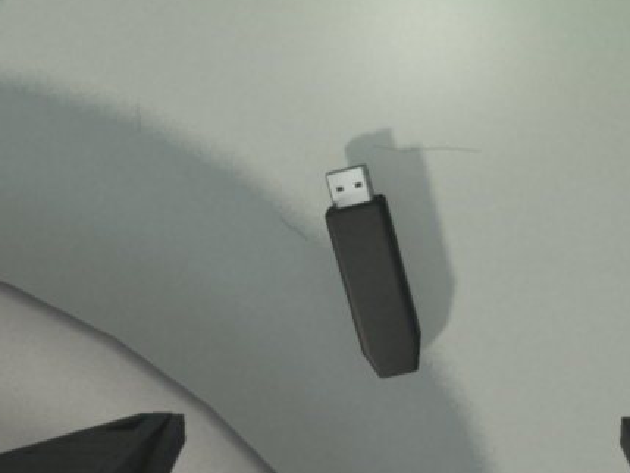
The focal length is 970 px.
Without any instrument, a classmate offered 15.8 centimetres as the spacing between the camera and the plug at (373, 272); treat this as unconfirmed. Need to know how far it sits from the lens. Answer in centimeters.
The plug at (373, 272) sits about 18.5 cm away.
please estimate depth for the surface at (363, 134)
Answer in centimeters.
Depth: 18.7 cm.
